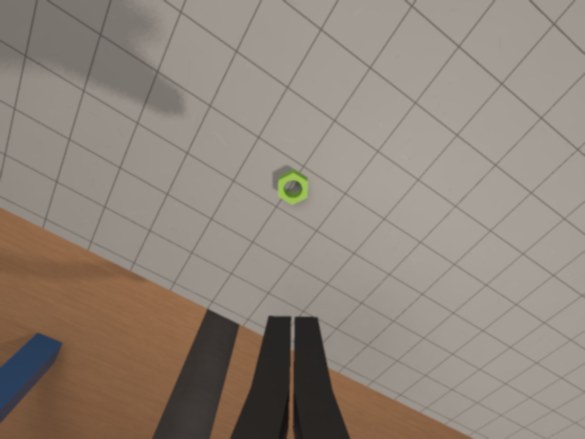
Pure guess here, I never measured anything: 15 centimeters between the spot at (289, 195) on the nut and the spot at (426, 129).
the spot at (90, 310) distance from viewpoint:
121.9 centimeters
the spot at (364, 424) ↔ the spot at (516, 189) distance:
164.8 centimeters
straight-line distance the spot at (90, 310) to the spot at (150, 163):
127.6 centimeters
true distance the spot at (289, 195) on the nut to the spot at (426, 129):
12.9 centimeters
